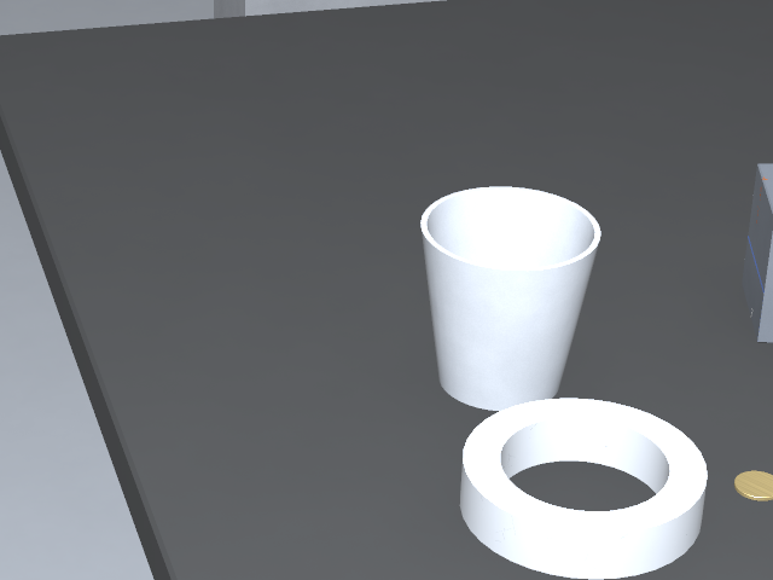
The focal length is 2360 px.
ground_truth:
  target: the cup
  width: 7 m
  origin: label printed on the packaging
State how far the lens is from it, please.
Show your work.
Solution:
7 m can't be right, so I'll go by the picture.
True size ≈ 7.5 cm
Edge pixels: (430, 306), (586, 287)
Size in pixels = √((586 - 430)² + (306 - 287)²) = 157 px
Distance from the camera = focal length × true size / size in pixels = 2360 × 7.5 / 157 = 112.7 cm
